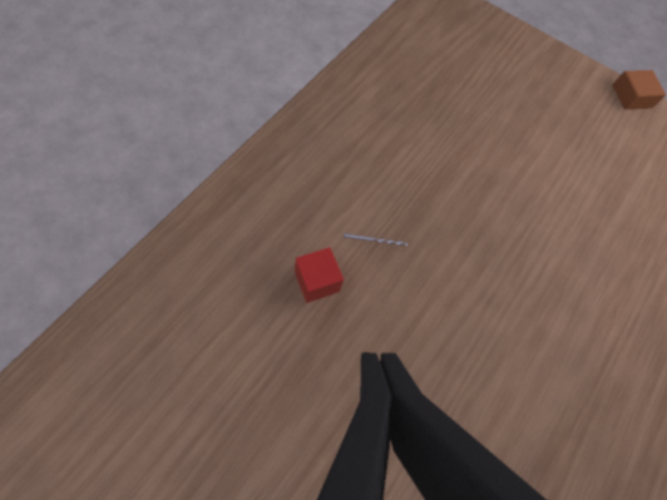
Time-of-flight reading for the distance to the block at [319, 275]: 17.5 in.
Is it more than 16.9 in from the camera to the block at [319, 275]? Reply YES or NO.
YES.
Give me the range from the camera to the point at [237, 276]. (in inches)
18.6
